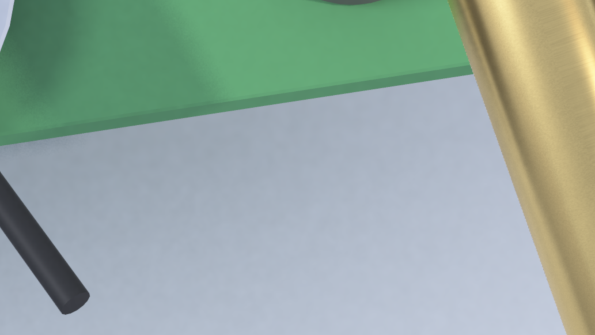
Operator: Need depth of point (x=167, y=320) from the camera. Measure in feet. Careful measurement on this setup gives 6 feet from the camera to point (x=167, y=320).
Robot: The depth is 6 feet.
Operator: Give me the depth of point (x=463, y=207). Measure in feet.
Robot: The depth is 6 feet.
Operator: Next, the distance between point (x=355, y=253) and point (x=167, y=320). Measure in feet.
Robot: I get 1 foot.
